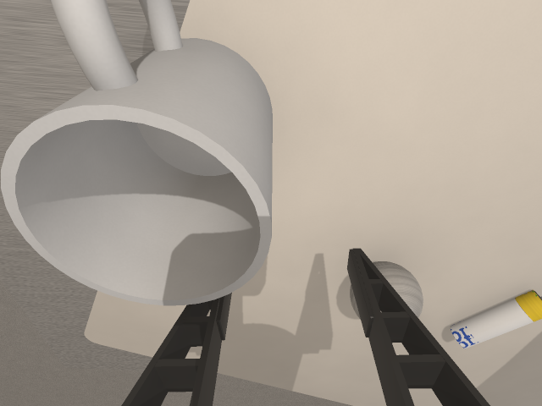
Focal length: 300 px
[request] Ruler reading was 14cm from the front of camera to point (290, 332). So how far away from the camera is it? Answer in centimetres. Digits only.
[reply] 14
